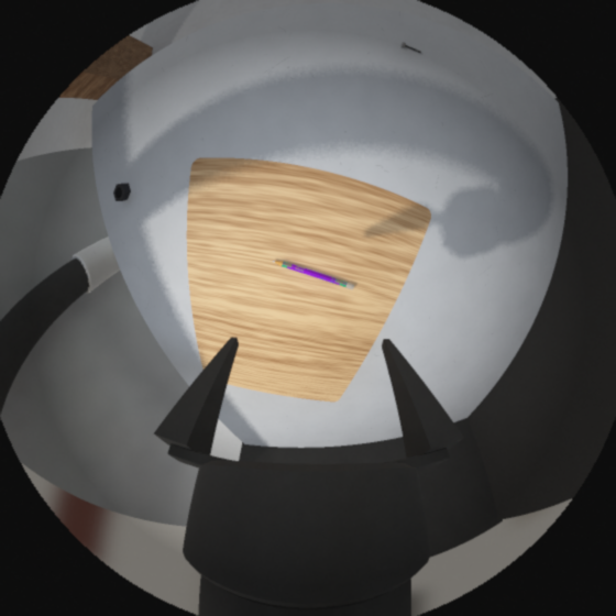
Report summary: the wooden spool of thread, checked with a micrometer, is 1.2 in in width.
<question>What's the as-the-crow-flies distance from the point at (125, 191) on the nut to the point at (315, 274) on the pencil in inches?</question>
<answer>~11.5 in</answer>
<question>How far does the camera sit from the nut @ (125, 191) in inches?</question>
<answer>~6.5 in</answer>
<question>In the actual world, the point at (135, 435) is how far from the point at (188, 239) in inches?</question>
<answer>~21.4 in</answer>
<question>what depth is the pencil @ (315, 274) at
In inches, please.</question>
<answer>~9.5 in</answer>
